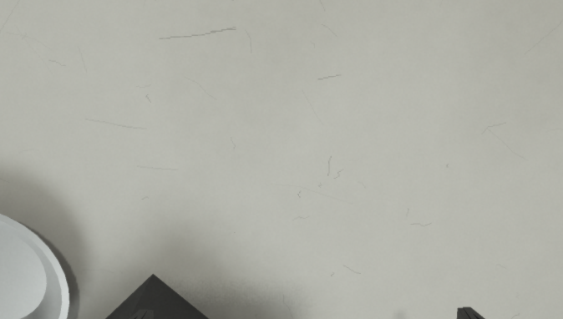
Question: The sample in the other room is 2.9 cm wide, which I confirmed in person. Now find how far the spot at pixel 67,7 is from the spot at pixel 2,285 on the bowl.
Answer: Approximately 12.7 cm.

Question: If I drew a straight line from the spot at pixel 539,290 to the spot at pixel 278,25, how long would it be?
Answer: That's roughly 17.9 cm.

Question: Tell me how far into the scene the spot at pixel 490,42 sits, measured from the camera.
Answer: 17.8 cm, roughly.

